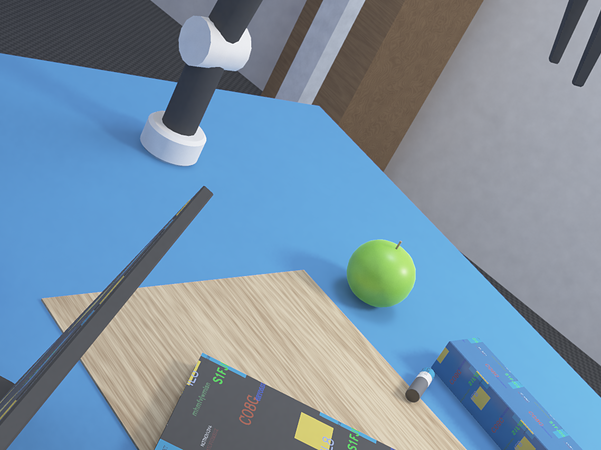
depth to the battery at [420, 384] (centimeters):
82
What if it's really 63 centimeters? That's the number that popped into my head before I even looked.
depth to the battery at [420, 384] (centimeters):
82
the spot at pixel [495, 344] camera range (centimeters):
98.7
